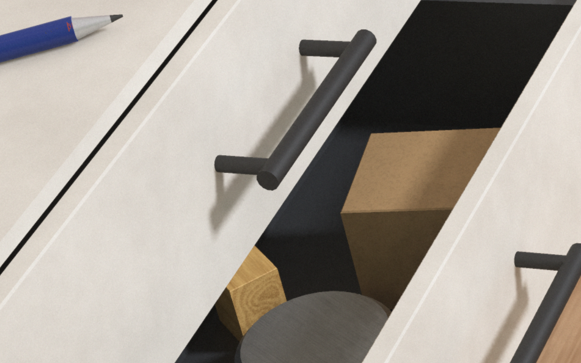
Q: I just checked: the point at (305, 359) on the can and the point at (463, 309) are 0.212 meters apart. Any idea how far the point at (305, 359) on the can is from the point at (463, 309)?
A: 0.212 meters
